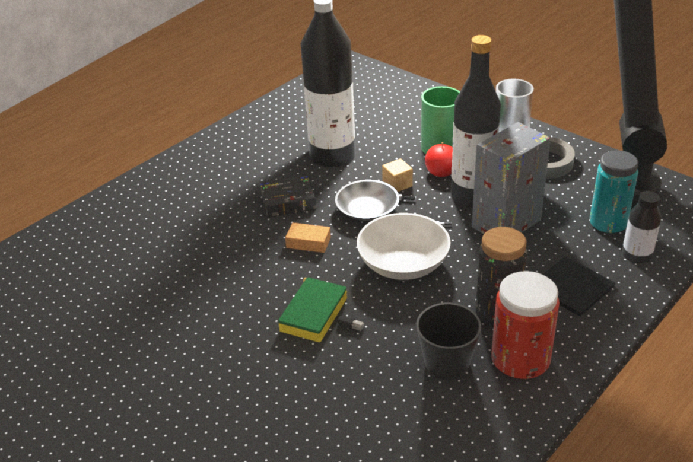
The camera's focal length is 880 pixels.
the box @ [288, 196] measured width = 0.09 m
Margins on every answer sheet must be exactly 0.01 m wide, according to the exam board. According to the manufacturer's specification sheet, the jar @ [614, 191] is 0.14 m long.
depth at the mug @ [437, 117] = 1.62 m
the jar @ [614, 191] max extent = 0.14 m
